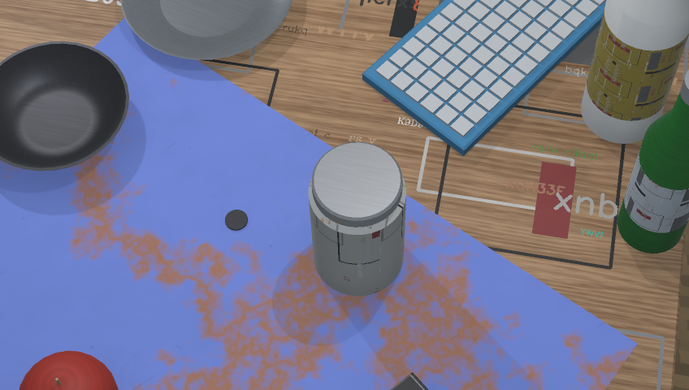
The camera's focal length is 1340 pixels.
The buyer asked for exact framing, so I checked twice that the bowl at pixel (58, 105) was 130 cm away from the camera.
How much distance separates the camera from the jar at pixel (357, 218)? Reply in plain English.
The depth is 107.6 cm.

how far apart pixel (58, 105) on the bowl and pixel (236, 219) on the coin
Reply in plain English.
I get 21.8 cm.

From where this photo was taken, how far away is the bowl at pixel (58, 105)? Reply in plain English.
The depth is 130 cm.

